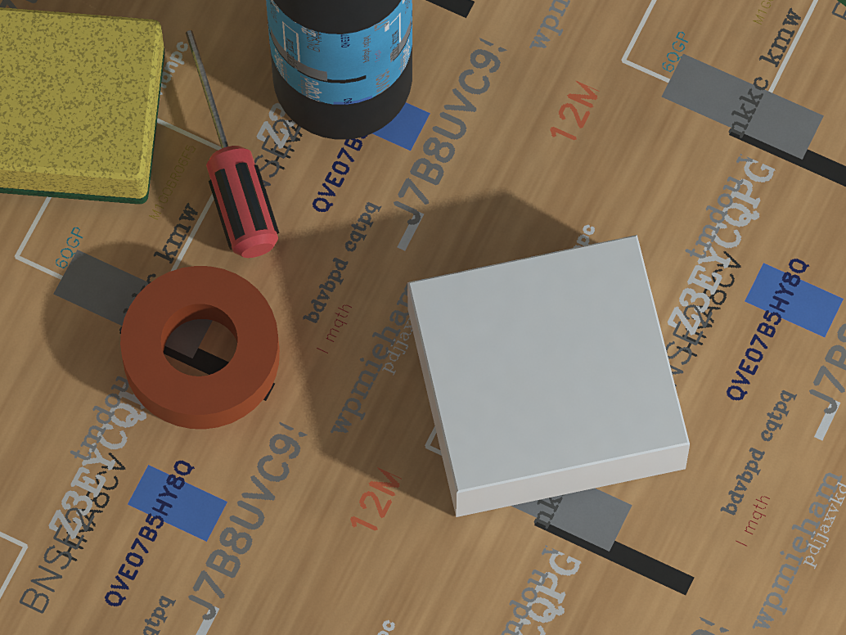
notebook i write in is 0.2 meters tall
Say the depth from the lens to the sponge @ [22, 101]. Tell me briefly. Measured from the camera, the sponge @ [22, 101] is 1.96 meters away.
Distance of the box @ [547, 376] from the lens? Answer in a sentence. Relative to the camera, the box @ [547, 376] sits at a depth of 1.91 meters.
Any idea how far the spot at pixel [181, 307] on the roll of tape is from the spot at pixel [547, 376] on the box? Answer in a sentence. From the spot at pixel [181, 307] on the roll of tape to the spot at pixel [547, 376] on the box it is 0.16 meters.
